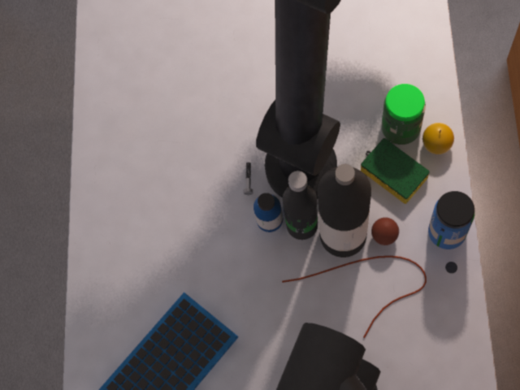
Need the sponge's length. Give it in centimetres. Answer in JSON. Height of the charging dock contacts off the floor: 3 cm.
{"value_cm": 11}
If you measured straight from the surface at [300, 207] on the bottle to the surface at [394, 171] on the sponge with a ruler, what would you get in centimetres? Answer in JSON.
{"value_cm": 24}
